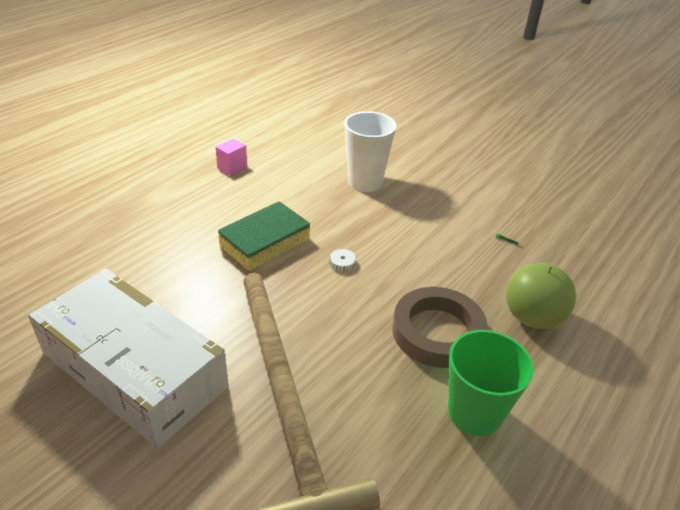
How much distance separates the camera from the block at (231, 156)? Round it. ~98 cm
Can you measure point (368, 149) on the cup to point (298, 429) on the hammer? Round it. ~46 cm
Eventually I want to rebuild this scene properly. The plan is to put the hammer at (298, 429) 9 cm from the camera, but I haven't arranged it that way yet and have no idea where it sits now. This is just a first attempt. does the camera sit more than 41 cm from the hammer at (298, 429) yes
